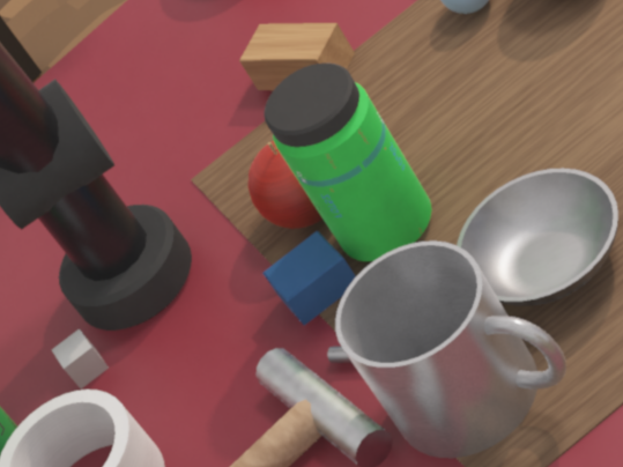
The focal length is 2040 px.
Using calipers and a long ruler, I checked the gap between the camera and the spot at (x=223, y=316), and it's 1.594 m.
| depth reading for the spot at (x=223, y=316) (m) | 1.594 |
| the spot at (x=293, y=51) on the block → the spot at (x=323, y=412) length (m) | 0.387 |
